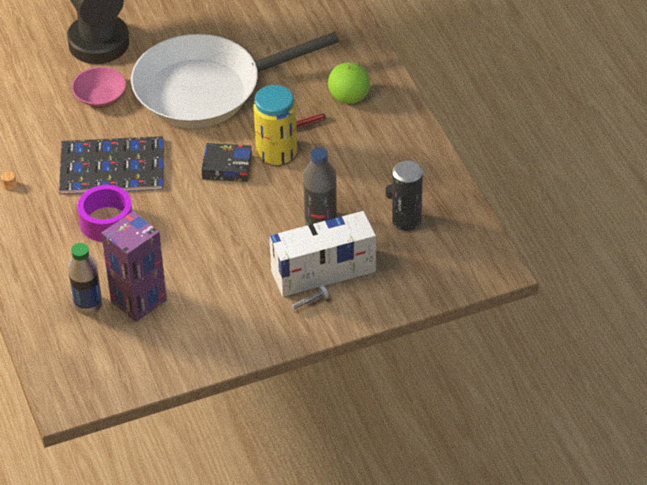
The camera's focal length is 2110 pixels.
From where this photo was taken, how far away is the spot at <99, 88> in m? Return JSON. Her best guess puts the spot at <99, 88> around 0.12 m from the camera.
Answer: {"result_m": 4.04}
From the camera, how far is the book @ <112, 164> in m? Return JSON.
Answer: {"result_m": 3.89}
